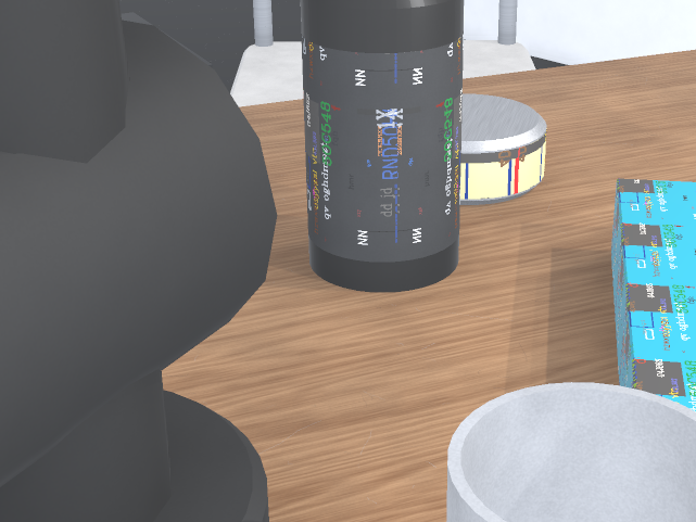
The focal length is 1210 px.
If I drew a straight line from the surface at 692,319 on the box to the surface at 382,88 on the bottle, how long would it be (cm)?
15.7cm
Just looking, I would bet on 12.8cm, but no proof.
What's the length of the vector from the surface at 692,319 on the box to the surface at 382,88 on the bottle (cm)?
15.7cm
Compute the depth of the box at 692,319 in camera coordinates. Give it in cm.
42.6cm
